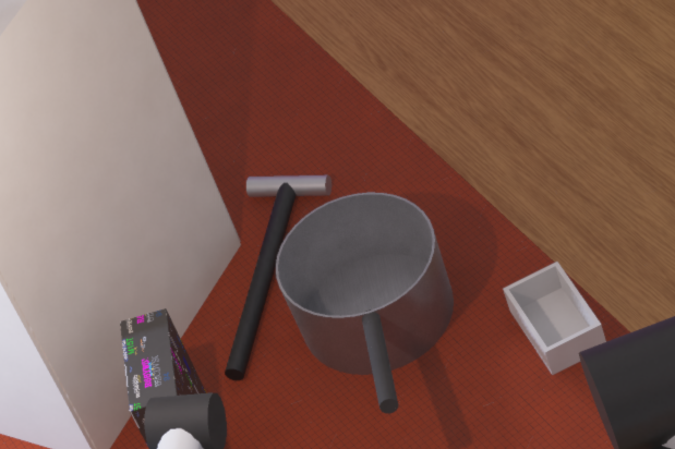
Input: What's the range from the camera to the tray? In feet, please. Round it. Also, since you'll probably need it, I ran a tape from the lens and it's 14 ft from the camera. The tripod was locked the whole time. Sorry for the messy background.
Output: 14 ft.
